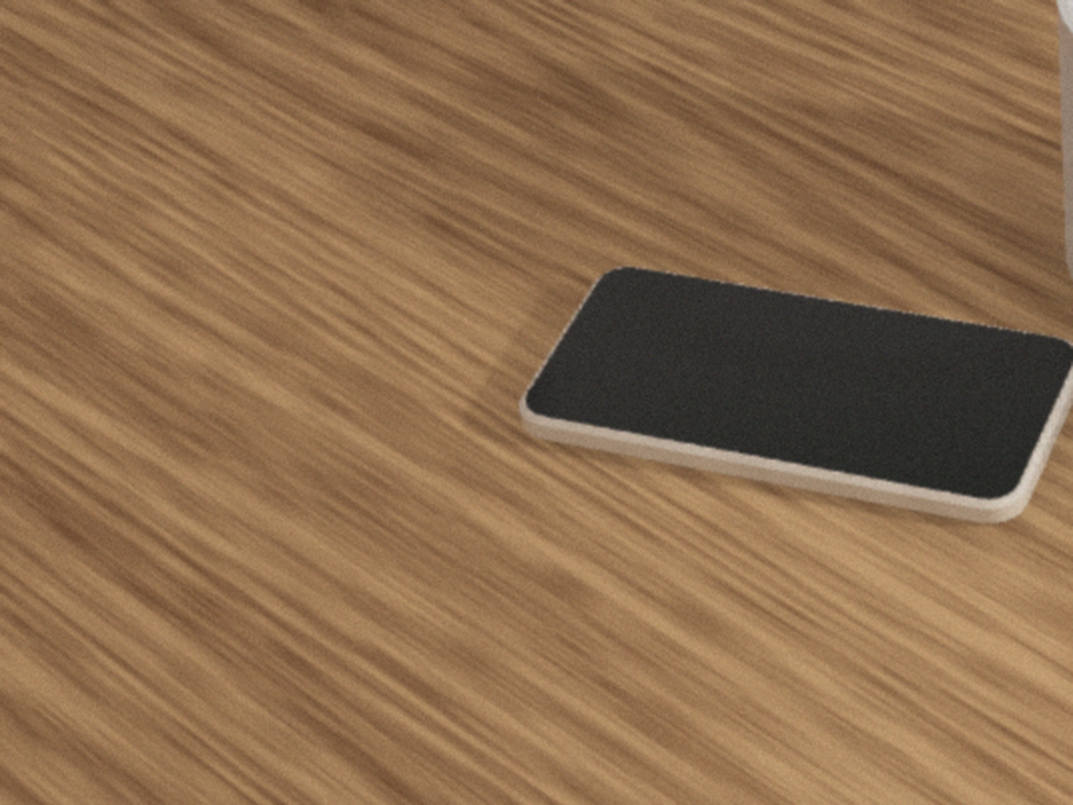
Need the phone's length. 14 centimeters.
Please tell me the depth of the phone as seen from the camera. 79 centimeters.
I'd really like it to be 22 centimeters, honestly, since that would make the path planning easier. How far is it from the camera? 79 centimeters.
